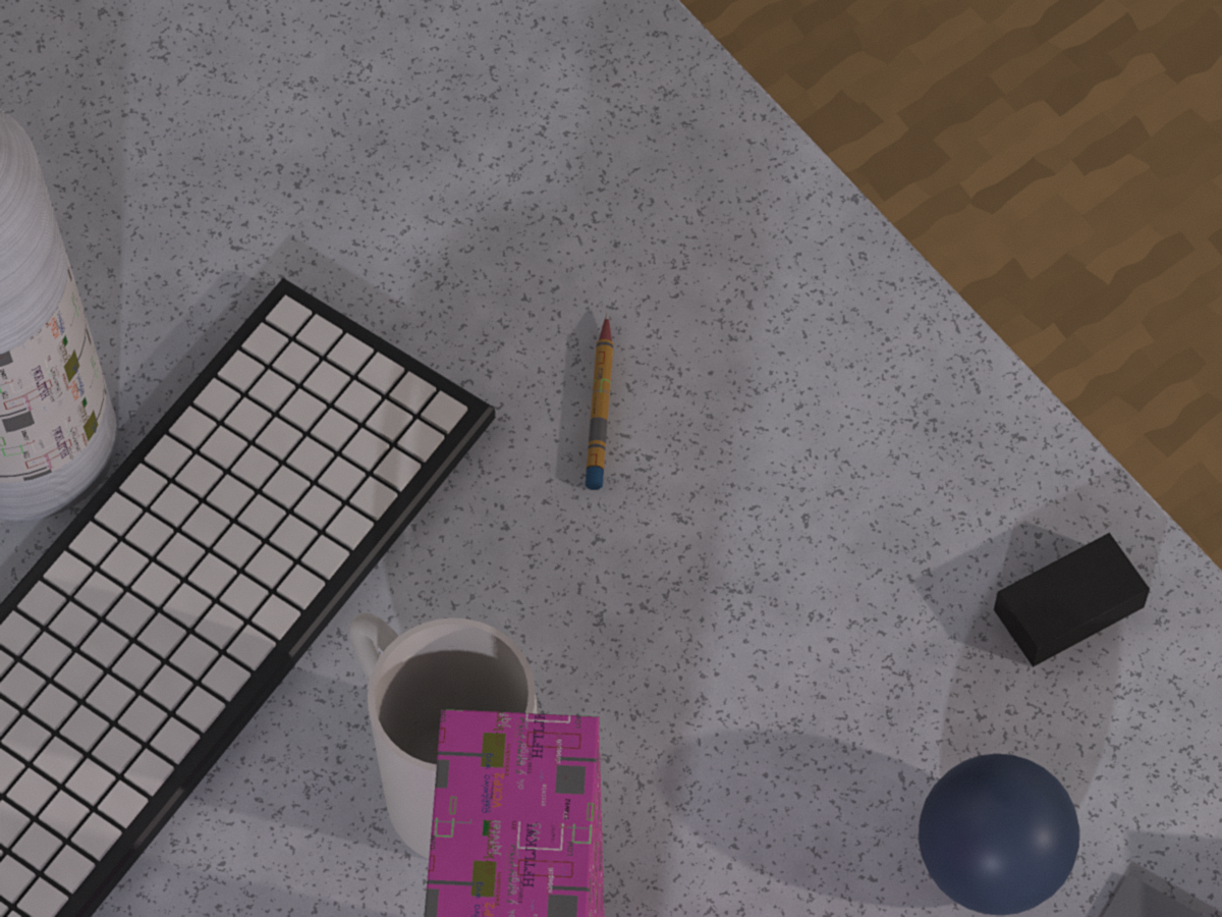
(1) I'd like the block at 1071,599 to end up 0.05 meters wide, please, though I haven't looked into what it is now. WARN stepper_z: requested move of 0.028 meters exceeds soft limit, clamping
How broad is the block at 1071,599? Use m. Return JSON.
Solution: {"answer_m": 0.04}
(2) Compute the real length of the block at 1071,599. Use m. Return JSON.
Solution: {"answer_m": 0.07}
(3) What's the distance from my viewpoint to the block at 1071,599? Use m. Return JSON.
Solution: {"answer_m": 1.49}
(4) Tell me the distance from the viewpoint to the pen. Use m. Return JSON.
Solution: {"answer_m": 1.55}
